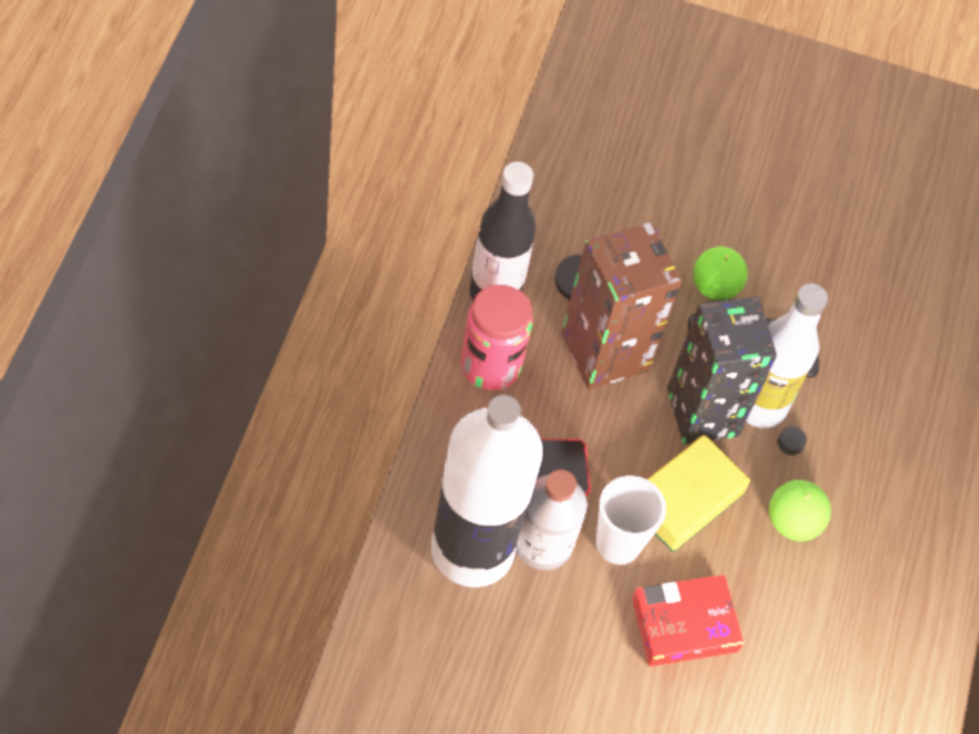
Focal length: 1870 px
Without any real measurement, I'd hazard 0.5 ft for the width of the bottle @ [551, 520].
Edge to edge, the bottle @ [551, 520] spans 0.2 ft.
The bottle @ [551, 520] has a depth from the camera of 6.2 ft.
